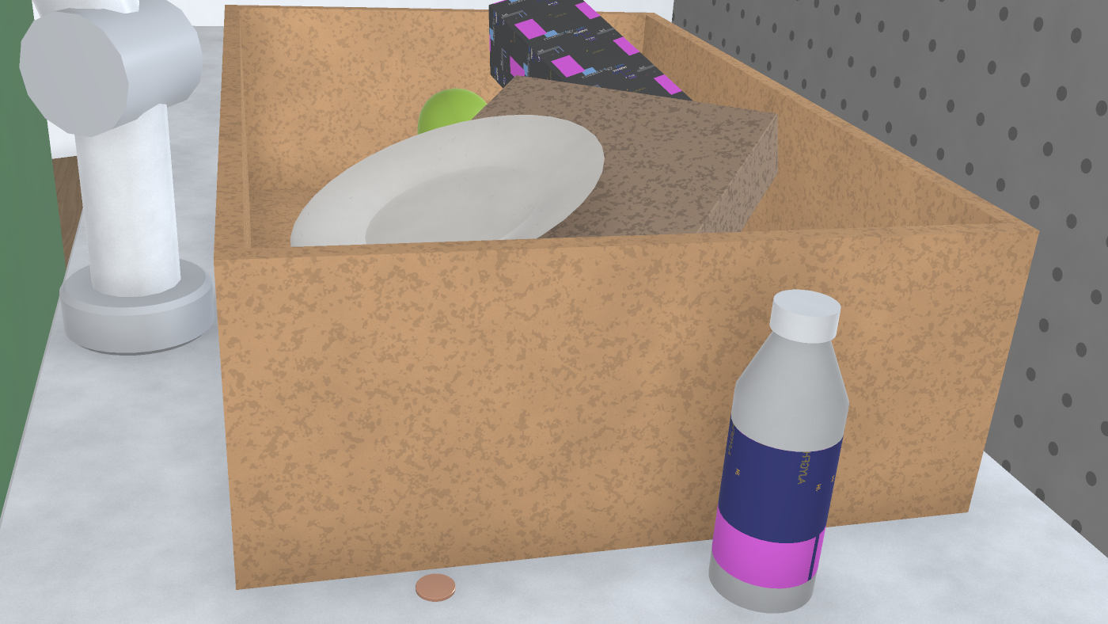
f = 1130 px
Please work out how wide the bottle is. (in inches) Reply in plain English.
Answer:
roughly 2 in
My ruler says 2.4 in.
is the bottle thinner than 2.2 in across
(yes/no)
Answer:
No.
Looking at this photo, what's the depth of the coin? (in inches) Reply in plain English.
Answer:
The depth is 25.5 in.
